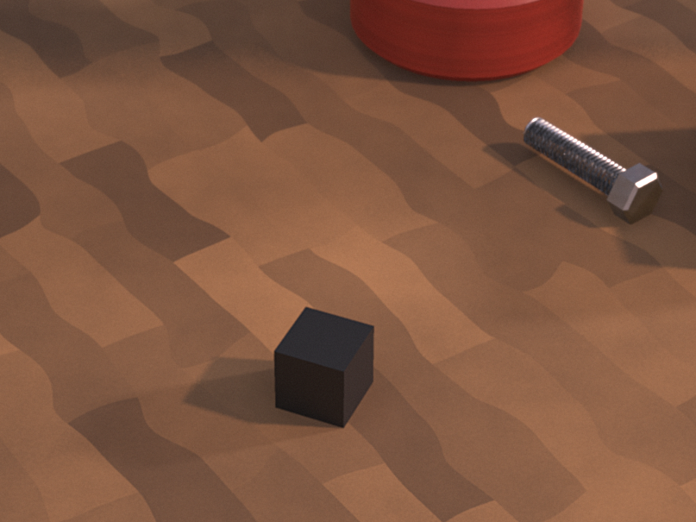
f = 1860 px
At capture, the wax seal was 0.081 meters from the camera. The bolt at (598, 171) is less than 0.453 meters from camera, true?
no
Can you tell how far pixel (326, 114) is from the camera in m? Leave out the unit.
0.621
